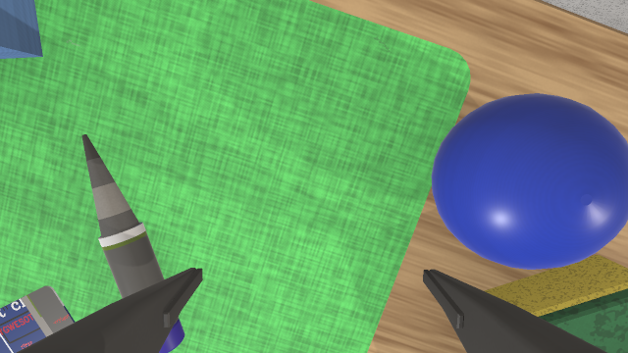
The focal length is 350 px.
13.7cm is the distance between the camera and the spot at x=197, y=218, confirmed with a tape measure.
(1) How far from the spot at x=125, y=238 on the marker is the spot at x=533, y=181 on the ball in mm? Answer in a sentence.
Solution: The distance from the spot at x=533, y=181 on the ball to the spot at x=125, y=238 on the marker is 127 millimeters.
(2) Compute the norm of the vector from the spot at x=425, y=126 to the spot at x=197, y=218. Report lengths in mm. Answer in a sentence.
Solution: The direct distance between the spot at x=425, y=126 and the spot at x=197, y=218 works out to 94 millimeters.
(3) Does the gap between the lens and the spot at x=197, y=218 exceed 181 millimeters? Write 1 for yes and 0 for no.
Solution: 0
